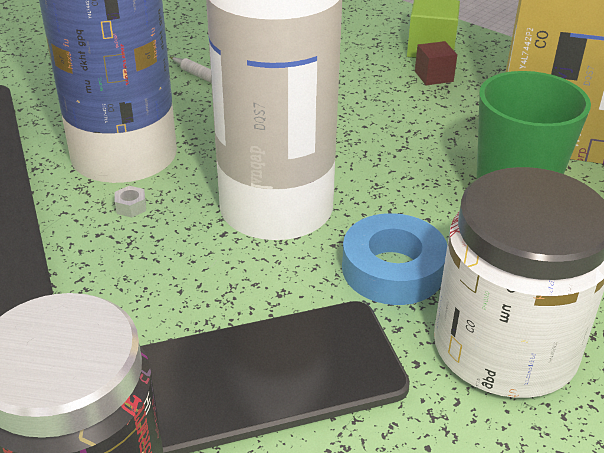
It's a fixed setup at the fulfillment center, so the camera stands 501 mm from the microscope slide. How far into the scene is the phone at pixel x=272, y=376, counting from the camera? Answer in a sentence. It's about 432 mm away.
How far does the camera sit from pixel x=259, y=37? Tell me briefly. Approximately 443 mm.
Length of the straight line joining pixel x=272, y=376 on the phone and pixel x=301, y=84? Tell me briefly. Roughly 160 mm.
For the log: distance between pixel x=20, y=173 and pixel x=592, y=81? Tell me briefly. 391 mm
